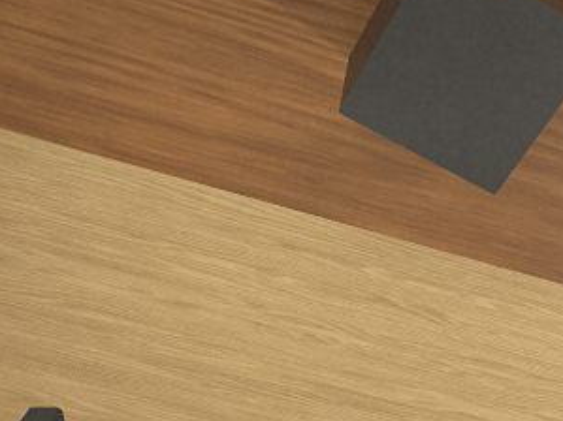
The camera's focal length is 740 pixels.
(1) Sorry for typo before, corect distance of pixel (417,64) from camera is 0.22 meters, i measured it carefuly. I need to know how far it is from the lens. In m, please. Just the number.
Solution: 0.22
